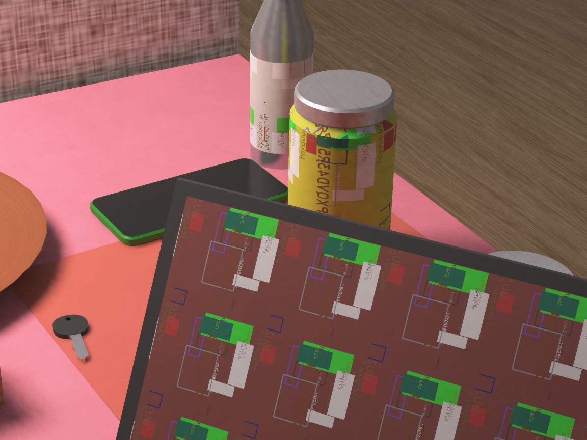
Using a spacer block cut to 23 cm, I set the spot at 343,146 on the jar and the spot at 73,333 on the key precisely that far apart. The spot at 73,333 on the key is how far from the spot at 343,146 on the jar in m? 0.23 meters
